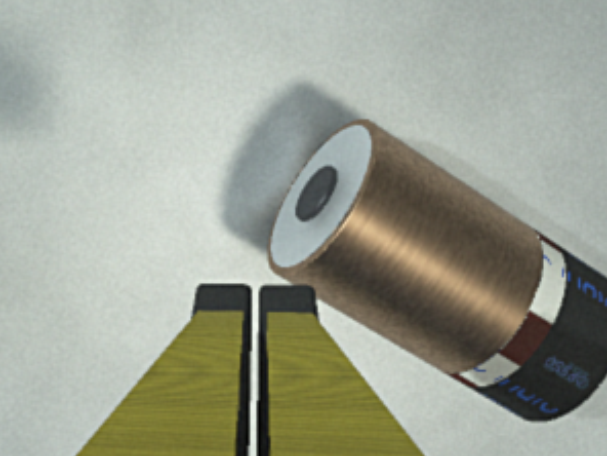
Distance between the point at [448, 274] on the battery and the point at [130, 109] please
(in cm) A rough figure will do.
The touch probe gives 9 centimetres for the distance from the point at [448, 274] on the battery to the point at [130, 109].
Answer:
9 centimetres
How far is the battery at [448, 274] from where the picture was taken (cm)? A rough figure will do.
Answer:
24 centimetres
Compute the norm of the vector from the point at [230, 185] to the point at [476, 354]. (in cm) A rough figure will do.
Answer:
8 centimetres
